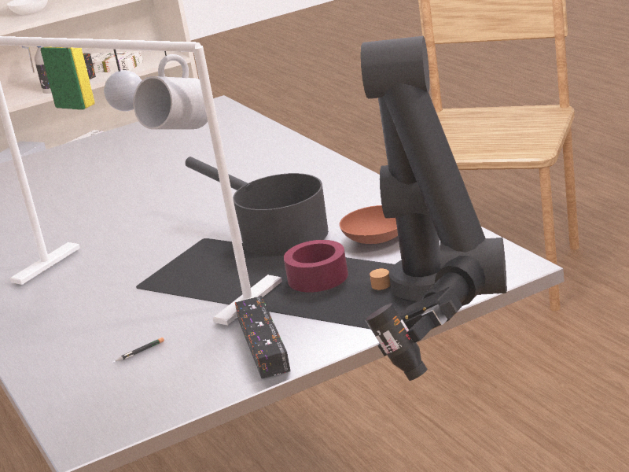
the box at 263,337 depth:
185 centimetres
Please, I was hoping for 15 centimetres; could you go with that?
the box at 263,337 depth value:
185 centimetres
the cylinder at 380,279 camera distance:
200 centimetres
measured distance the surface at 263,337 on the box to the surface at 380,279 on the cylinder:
26 centimetres
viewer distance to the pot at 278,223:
216 centimetres
